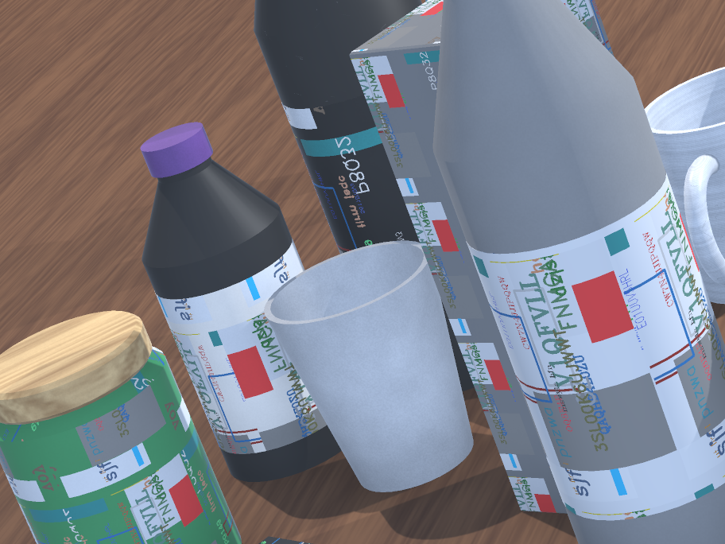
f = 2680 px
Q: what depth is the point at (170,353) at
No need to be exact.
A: 143 centimetres
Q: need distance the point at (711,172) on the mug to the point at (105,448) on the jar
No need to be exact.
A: 30 centimetres
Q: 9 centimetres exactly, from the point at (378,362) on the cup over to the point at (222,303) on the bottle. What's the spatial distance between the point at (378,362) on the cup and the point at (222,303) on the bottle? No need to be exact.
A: 9 centimetres
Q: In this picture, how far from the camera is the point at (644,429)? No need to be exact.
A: 92 centimetres
